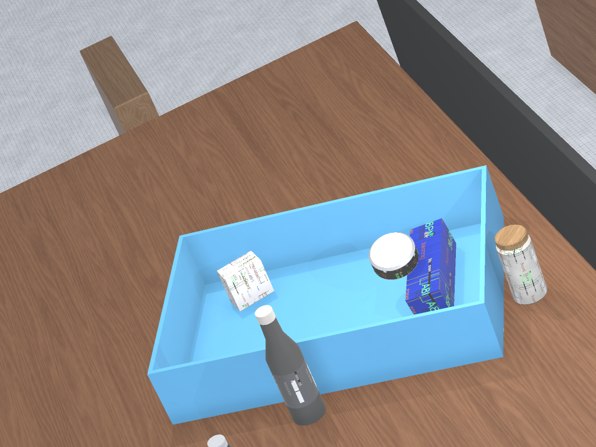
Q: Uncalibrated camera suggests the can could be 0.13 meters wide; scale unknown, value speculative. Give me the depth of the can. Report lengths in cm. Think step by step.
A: True size ~ 8.4 cm
Edge pixels: (372, 265), (415, 246)
Size in pixels = sqrt((415 - 372)**2 + (265 - 246)**2) = 47 px
Focal length ~ 1860 px
Distance = focal length * true size / size in pixels = 1860 * 8.4 / 47 = 332.4 cm
